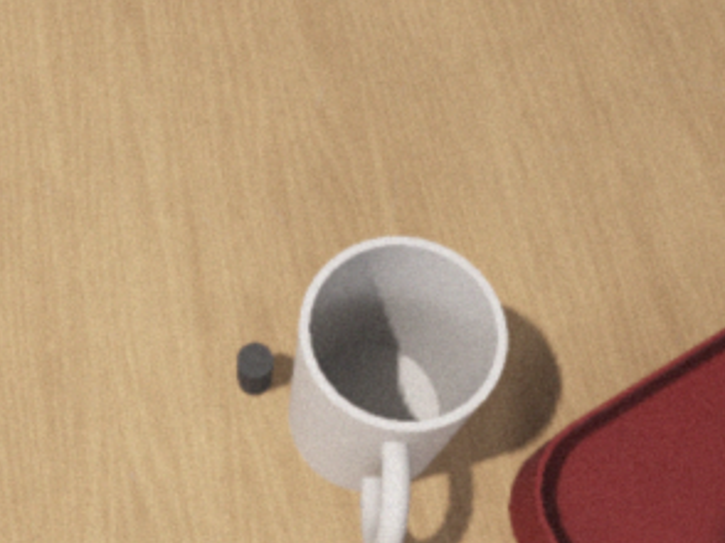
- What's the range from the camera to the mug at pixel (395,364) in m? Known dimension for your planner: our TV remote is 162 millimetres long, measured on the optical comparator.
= 0.414
